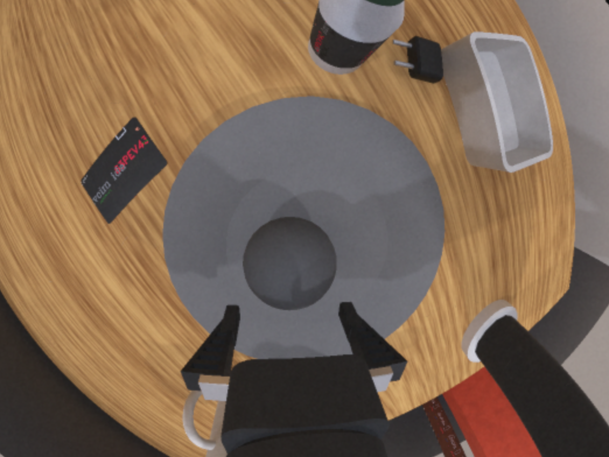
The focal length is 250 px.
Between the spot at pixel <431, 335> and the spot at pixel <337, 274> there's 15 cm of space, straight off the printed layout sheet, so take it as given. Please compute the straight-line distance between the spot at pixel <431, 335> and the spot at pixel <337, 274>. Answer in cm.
15

